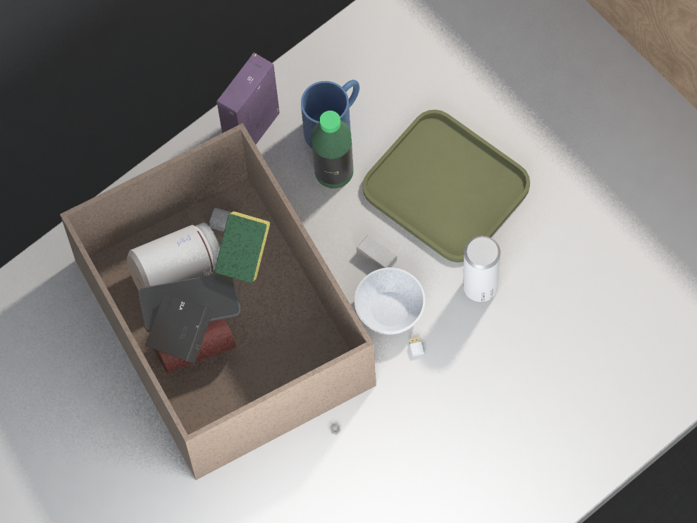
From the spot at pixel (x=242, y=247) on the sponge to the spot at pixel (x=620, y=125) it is 0.64 m.
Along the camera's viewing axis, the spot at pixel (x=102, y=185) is 4.35 m out.
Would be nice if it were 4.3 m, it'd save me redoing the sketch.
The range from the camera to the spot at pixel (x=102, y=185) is 4.35 m.
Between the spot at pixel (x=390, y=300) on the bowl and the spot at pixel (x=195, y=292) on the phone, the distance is 0.3 m.
